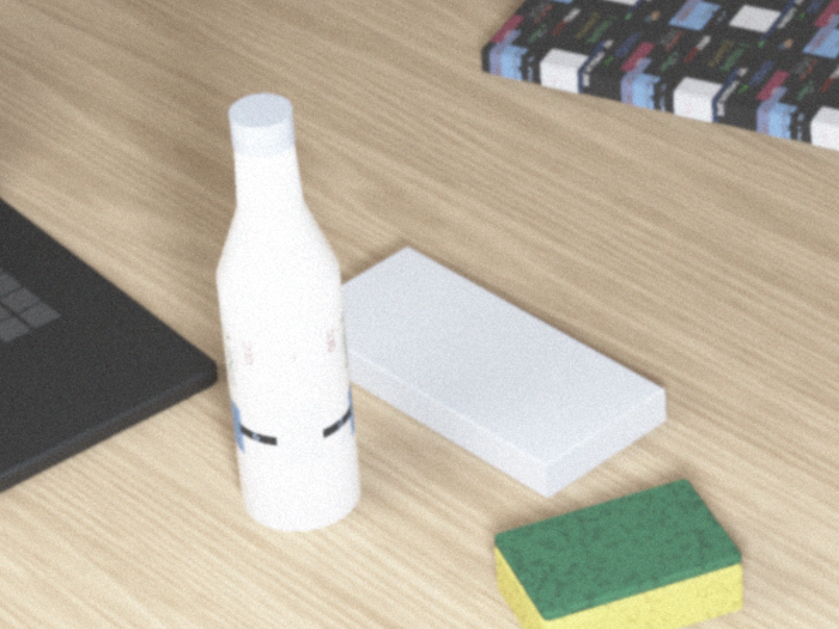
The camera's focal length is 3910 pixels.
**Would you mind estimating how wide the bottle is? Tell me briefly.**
The width of the bottle is 6 cm.

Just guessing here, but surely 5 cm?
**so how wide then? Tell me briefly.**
The span of the bottle from edge to edge is 6 cm.

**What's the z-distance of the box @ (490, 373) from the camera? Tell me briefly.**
The z-distance from the camera to the box @ (490, 373) is 202 cm.

